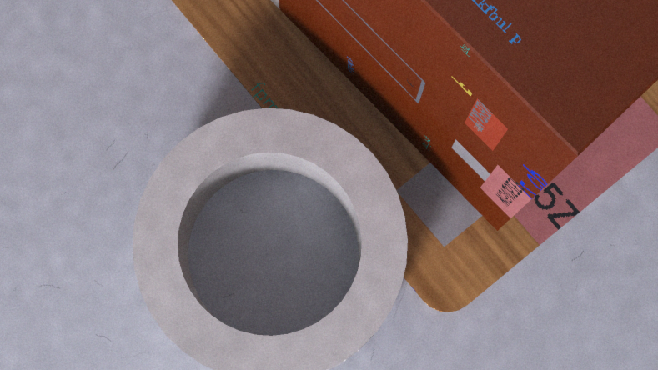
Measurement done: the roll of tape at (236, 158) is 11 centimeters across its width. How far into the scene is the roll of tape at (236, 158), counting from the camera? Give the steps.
Physical size ≈ 11.0 cm (from the question)
Edges: (156, 169), (382, 320)
Size in pixels = sqrt((382 - 156)^2 + (320 - 169)^2) = 272 px
Focal length ≈ 1450 px
Depth = focal length * physical size / size in pixels = 1450 * 11.0 / 272 = 58.6 cm
